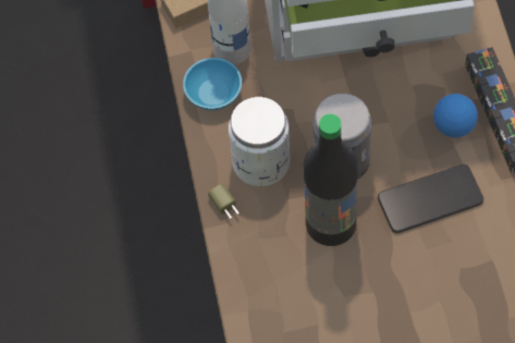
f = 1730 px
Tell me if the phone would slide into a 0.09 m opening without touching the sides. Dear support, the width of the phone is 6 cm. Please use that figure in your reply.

Yes

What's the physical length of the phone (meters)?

Approximately 0.13 m

